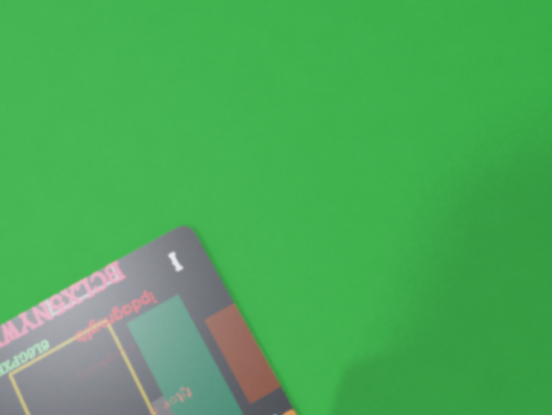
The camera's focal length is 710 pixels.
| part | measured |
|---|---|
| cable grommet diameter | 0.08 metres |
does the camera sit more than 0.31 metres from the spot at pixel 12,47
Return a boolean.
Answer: False
